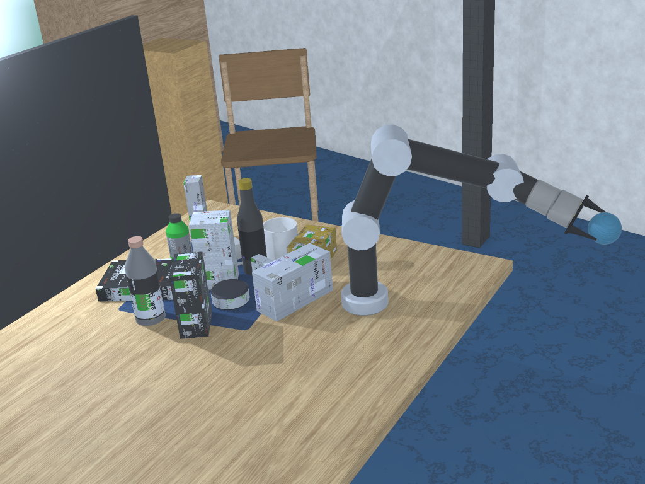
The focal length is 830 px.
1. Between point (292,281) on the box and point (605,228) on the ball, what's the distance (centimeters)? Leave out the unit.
65
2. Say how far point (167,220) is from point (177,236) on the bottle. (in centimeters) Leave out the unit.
50
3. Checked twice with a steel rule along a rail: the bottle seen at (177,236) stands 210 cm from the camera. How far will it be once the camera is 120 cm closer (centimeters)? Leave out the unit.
90
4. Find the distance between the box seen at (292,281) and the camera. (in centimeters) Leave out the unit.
185
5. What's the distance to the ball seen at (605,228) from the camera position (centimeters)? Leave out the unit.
176
